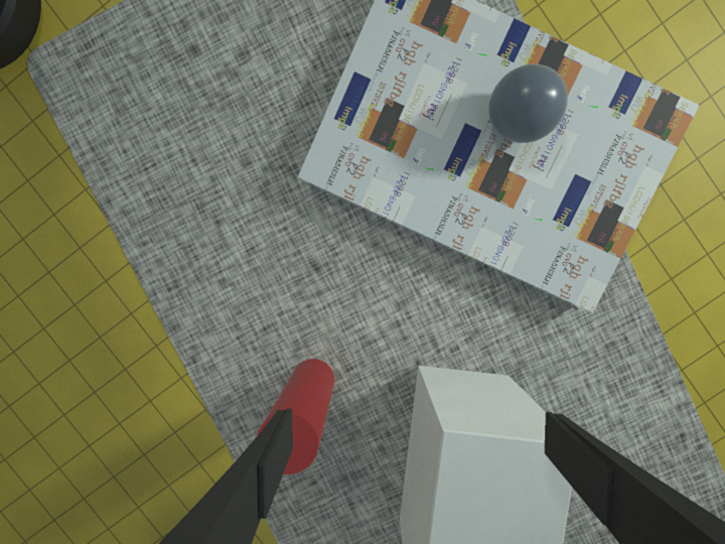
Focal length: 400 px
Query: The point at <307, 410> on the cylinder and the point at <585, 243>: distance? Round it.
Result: 19 cm
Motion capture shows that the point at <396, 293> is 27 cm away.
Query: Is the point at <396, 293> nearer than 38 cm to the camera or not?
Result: yes
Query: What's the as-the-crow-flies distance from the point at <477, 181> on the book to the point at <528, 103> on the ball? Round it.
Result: 5 cm
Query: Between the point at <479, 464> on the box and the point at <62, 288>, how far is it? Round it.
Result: 28 cm
